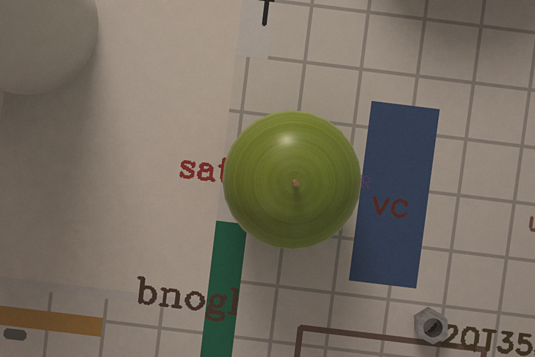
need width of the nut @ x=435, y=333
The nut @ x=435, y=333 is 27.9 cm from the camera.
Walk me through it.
Distance from the camera ≈ 27.9 cm (given)
Edges: (414, 316), (447, 335)
Span in the image = √((447 - 414)² + (335 - 316)²) = 38 px
Focal length ≈ 510 px
Real span = distance from the camera × span in the image / focal length = 27.9 × 38 / 510 = 2.1 cm
